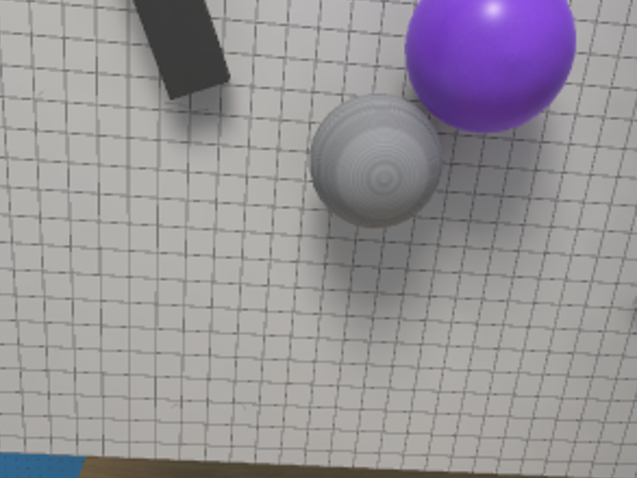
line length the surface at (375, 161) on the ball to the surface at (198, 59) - 0.088 m
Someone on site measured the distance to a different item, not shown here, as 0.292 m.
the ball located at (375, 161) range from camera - 0.313 m
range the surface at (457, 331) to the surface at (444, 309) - 0.015 m
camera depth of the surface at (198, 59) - 0.337 m
